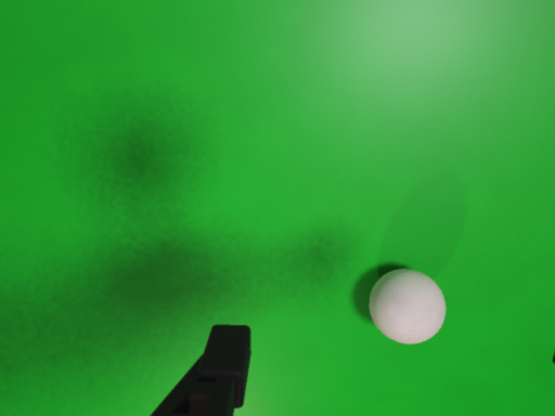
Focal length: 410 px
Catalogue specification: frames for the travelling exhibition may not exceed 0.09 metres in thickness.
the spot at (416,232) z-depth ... 0.23 metres
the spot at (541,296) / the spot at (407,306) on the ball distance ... 0.1 metres
